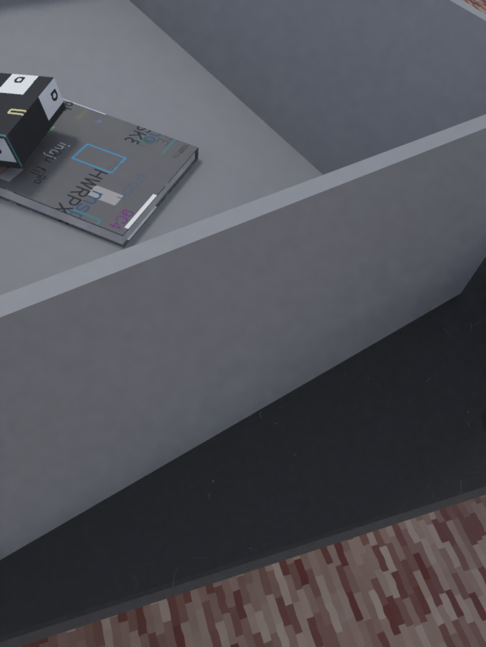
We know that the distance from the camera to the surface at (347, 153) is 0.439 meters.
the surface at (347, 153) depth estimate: 0.439 meters
